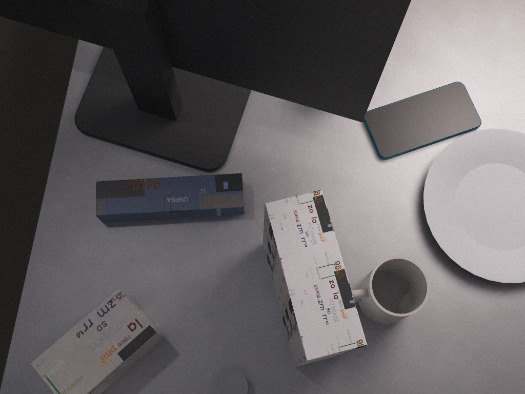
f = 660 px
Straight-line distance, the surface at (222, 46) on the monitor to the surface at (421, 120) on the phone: 33.3 centimetres.
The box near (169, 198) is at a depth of 84.3 centimetres.
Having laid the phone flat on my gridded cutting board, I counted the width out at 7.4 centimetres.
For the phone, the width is 7.4 centimetres.
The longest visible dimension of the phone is 15.2 centimetres.
